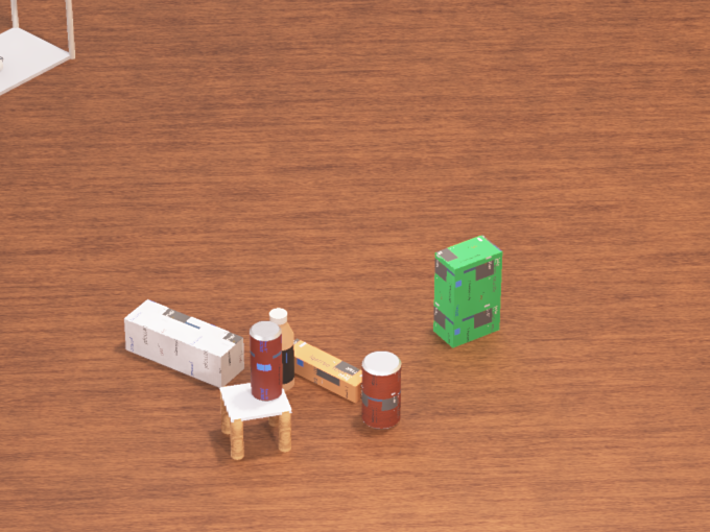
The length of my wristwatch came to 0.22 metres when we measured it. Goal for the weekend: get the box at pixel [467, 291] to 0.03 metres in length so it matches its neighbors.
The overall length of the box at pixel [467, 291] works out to 0.19 metres.
